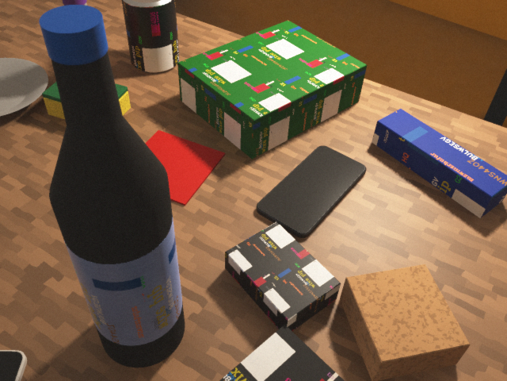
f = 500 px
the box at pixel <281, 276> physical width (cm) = 10
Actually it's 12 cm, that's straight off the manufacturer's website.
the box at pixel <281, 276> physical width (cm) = 12
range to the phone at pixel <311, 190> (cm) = 72
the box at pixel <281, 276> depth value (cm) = 59
